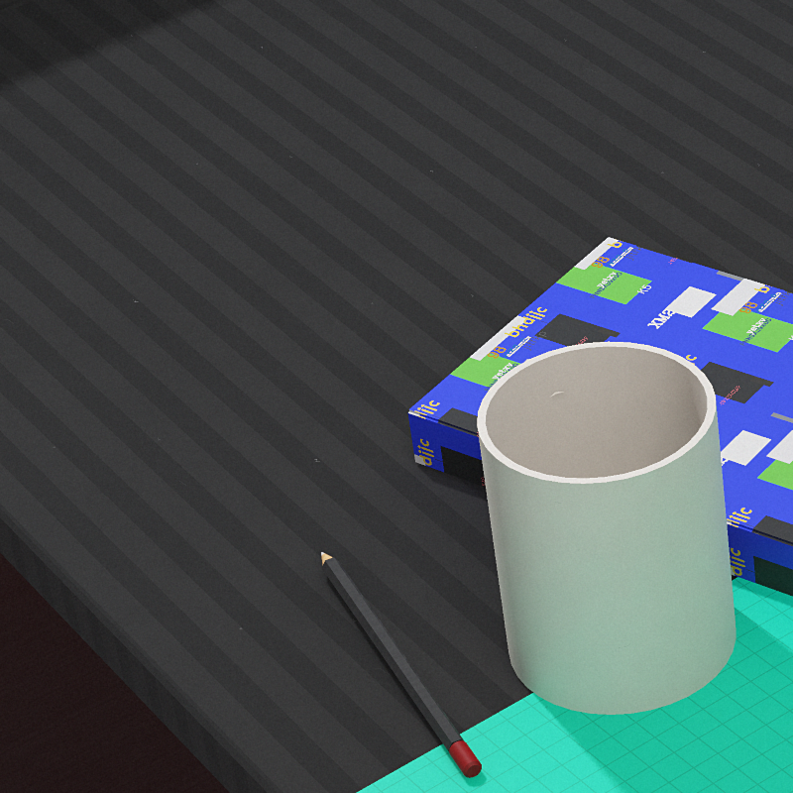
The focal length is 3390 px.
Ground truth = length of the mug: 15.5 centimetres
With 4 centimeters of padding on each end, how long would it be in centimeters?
23.5 centimeters
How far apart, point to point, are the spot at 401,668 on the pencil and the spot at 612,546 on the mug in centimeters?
Roughly 12.9 centimeters
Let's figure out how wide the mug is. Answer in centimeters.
Roughly 9.5 centimeters
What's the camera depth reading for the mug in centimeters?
Roughly 135.6 centimeters
